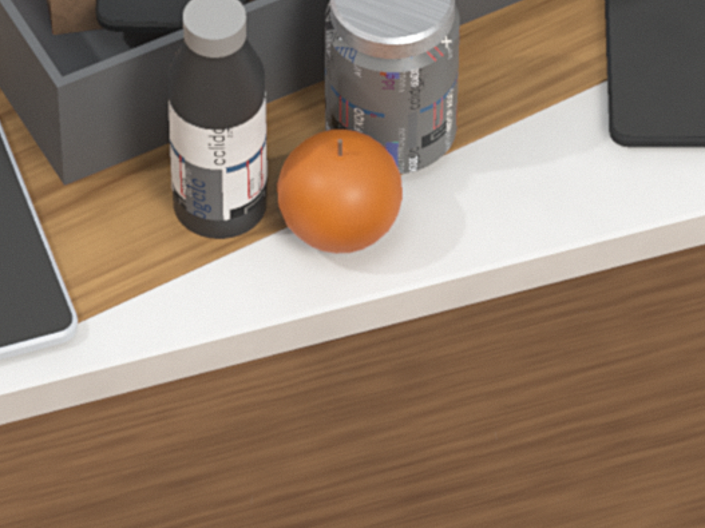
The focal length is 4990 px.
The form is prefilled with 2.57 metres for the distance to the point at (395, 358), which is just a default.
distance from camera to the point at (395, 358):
3.35 metres
